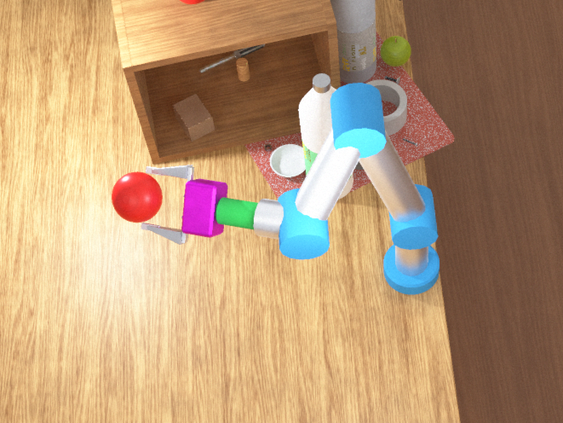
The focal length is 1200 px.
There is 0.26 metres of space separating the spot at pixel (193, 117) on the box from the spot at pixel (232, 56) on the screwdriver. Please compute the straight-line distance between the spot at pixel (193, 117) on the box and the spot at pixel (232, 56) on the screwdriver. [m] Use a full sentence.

As the crow flies, the spot at pixel (193, 117) on the box to the spot at pixel (232, 56) on the screwdriver is 0.26 metres.

